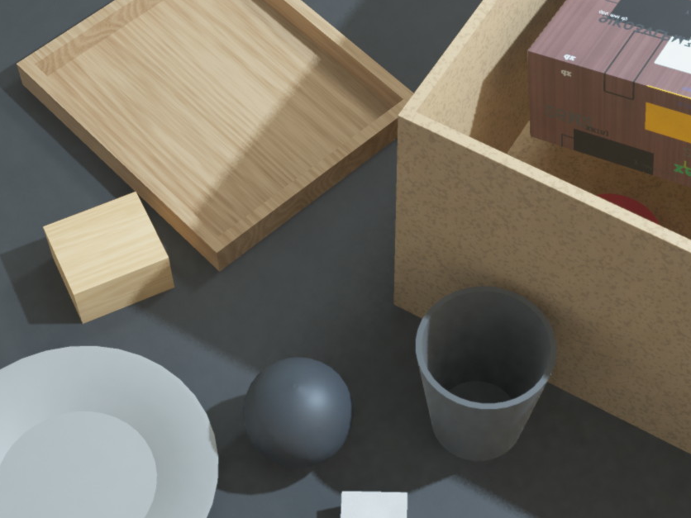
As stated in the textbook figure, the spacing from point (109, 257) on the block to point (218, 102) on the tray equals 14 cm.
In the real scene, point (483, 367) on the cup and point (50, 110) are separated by 31.2 cm, point to point.
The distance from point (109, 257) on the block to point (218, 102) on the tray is 14 cm.
